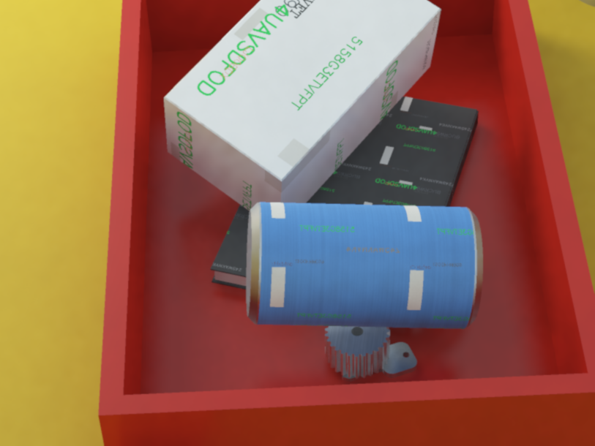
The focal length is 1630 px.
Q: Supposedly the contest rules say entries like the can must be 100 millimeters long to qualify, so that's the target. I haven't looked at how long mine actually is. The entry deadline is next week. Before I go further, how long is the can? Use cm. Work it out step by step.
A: Depth ≈ 85.4 cm
Opposite edges: (246, 263), (483, 268)
Size in the image = √((483 − 246)² + (268 − 263)²) = 237 px
Physical size = depth × size in the image / focal length = 85.4 × 237 / 1630 = 12.4 cm
